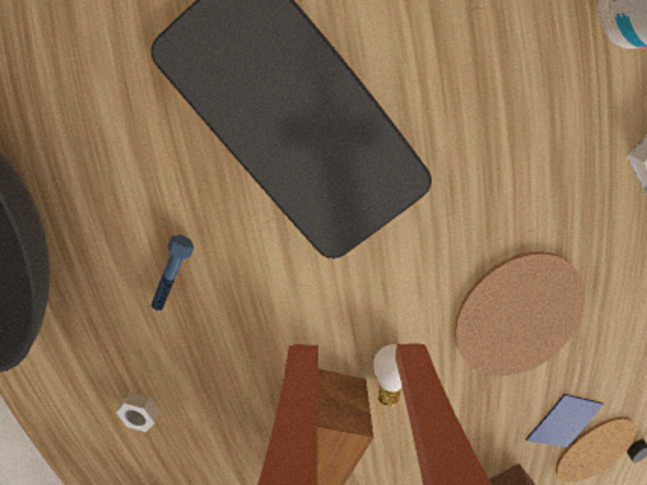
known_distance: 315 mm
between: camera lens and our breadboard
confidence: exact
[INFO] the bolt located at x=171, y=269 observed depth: 232 mm
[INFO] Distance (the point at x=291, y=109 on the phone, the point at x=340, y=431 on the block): 171 mm
